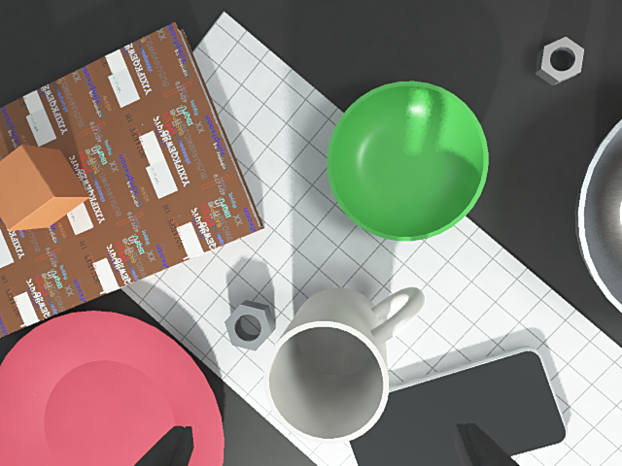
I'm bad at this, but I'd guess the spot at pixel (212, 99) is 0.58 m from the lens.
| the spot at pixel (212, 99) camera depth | 0.38 m |
